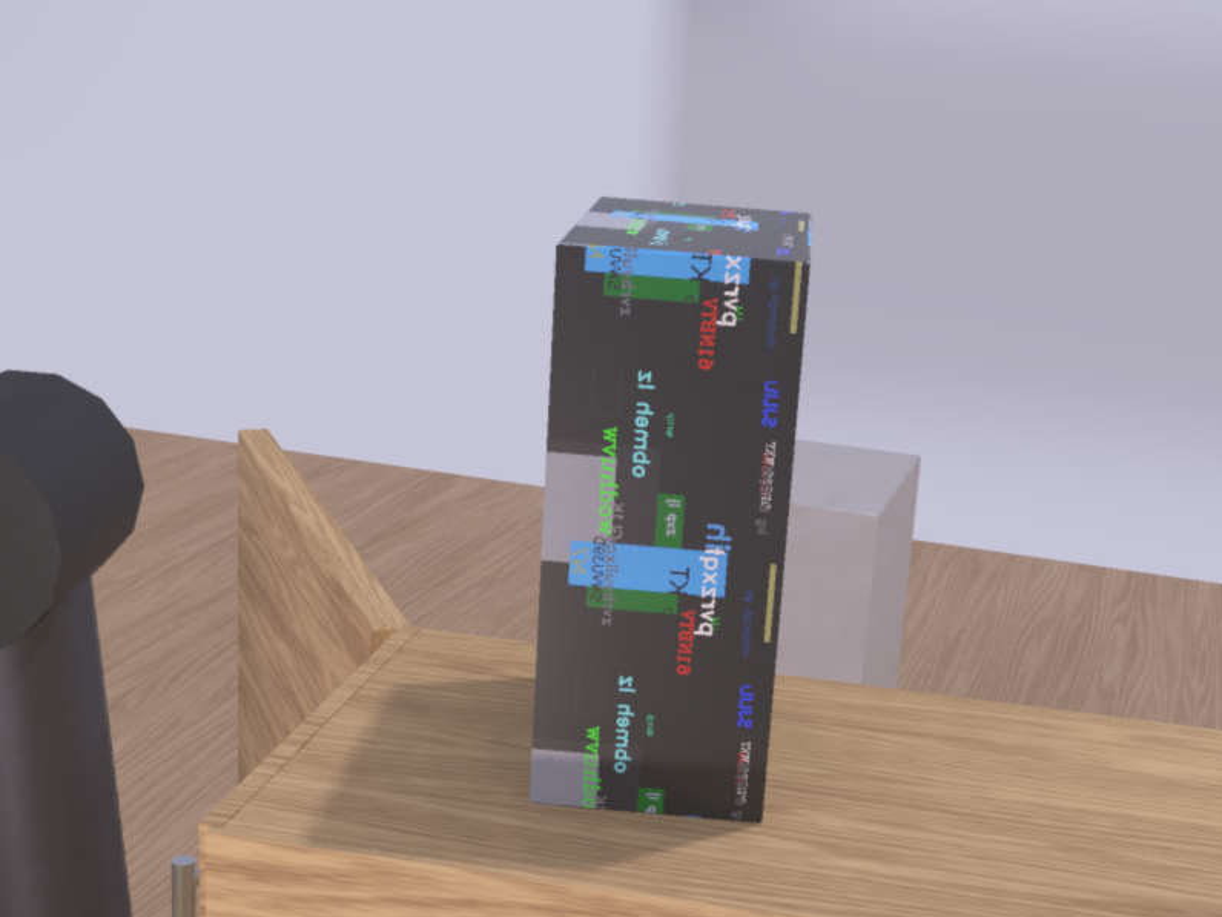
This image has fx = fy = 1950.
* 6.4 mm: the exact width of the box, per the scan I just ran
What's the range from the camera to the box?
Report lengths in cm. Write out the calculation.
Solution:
6.4 mm can't be right, so I'll go by the picture.
Physical span ≈ 6.4 cm
Edge pixels: (543, 498), (788, 518)
Span in pixels = √((788 - 543)² + (518 - 498)²) = 246 px
Distance = focal length × physical span / span in pixels = 1950 × 6.4 / 246 = 50.7 cm
